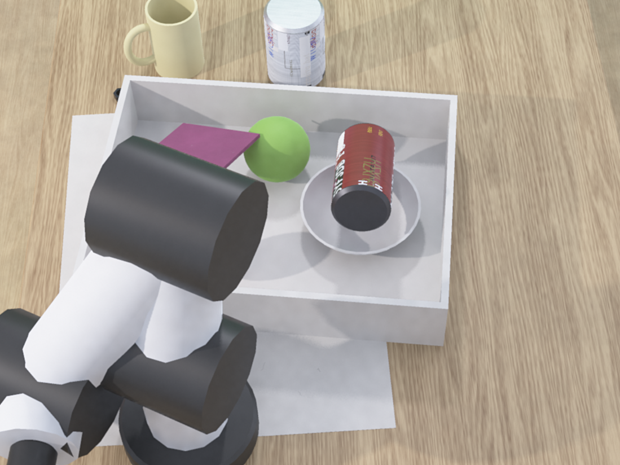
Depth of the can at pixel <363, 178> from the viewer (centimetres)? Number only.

131.4

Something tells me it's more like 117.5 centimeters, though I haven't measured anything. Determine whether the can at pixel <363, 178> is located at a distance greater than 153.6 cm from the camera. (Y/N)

N

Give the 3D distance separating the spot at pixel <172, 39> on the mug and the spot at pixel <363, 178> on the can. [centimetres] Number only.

34.7

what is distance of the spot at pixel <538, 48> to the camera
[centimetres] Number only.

158.4

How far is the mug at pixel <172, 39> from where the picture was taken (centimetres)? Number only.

150.5

